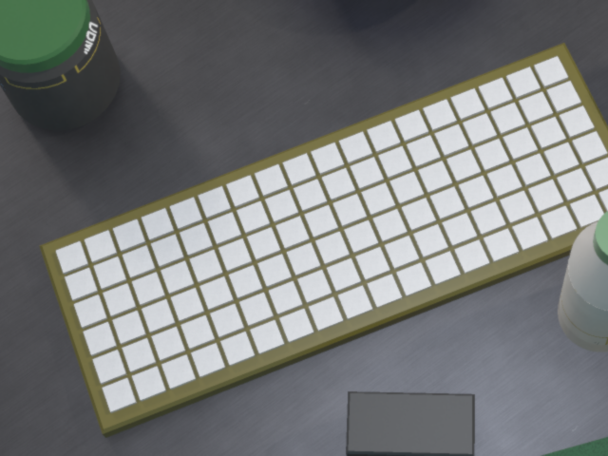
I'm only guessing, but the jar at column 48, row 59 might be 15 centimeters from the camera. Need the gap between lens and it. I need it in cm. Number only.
87.2
